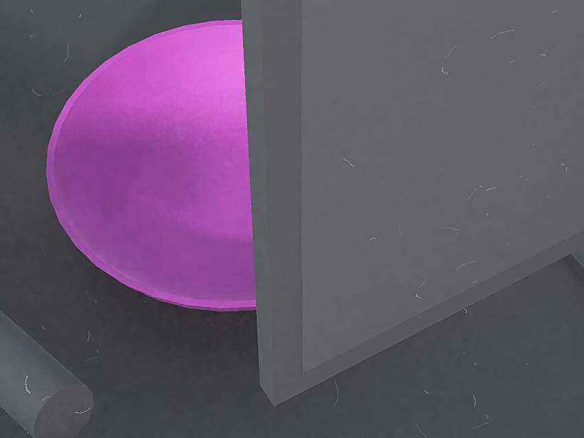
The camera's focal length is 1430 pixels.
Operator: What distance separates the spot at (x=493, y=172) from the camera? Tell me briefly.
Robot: Its depth is about 36.8cm.
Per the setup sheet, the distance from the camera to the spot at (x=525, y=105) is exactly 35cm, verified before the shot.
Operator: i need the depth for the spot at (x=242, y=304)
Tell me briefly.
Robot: That's 53.4cm.
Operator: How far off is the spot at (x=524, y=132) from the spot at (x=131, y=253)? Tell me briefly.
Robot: Straight line: 25.8cm.
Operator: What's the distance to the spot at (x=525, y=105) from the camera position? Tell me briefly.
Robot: It's 35cm away.
